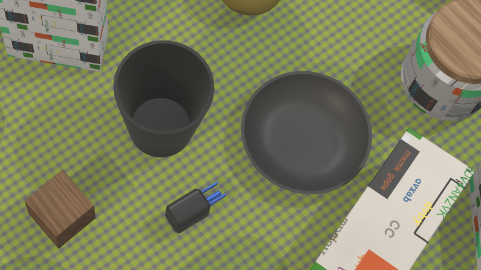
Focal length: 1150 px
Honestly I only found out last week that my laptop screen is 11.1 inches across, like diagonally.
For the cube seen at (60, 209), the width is 1.8 inches.
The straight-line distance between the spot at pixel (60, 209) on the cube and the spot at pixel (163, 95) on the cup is 6 inches.
